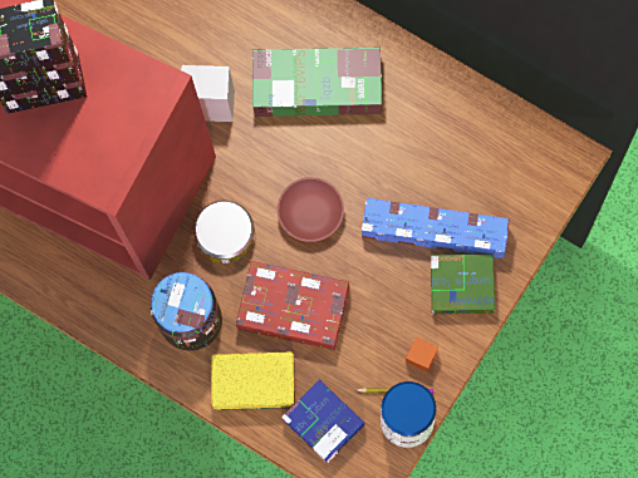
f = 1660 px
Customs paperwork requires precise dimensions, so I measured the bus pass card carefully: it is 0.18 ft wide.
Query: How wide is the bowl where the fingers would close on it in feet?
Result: 0.3 ft
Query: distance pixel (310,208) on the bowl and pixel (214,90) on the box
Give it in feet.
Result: 0.7 ft
